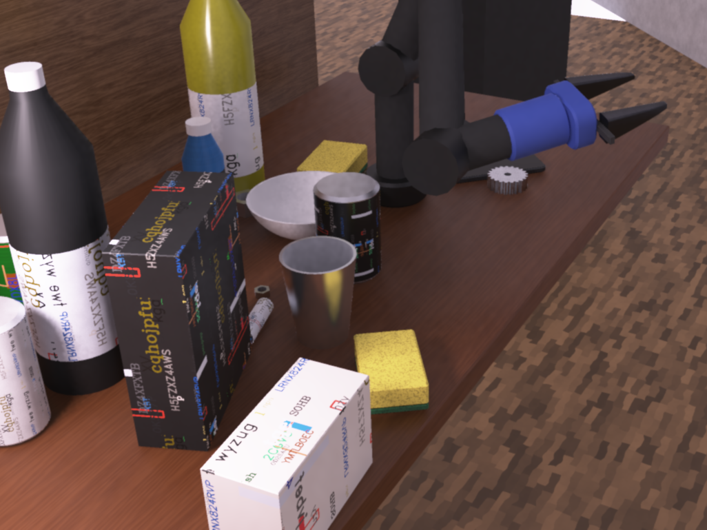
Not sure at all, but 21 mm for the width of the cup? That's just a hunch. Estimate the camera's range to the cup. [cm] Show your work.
Physical size ≈ 6.5 cm
Endpoints: (287, 292), (352, 292)
Apparent size = 352 - 287 = 65 px
Focal length ≈ 940 px
Depth = focal length × physical size / apparent size = 940 × 6.5 / 65 = 94.0 cm
